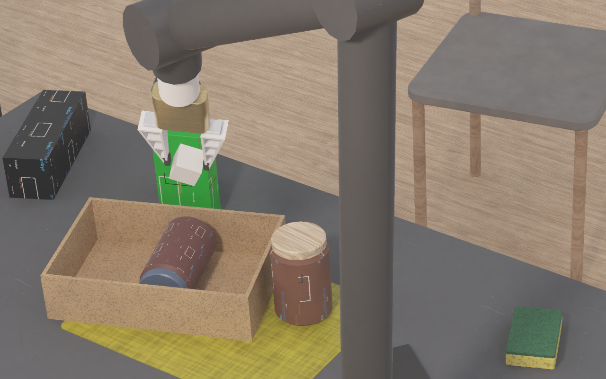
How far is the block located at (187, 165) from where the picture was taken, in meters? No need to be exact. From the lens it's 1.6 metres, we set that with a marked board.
1.6 metres
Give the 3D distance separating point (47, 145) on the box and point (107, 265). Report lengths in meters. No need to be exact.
0.2 metres
